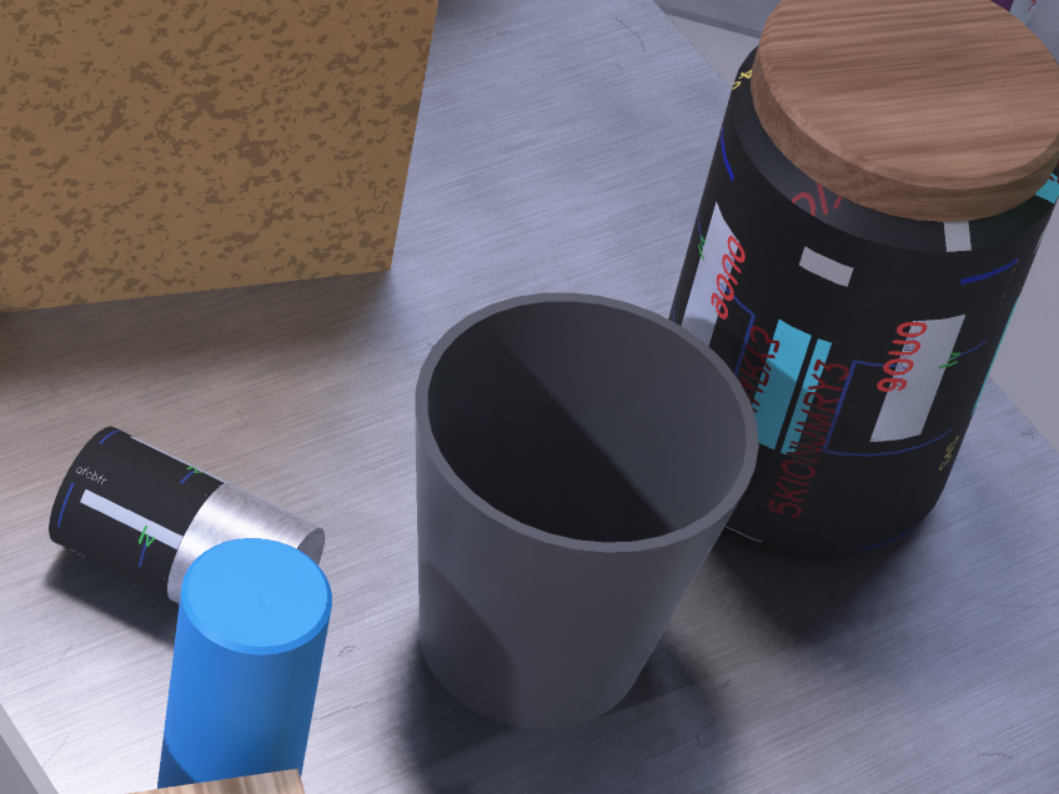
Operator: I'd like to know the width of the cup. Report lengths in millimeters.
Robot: 77 mm wide.
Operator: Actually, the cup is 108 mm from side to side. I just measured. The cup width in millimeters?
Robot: That's given as 108 mm.
